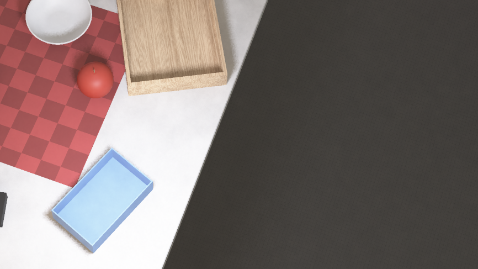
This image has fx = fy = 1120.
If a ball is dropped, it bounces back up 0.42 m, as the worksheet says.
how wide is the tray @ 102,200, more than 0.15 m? nope
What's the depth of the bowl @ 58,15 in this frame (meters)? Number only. 2.5
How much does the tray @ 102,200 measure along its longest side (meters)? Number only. 0.19
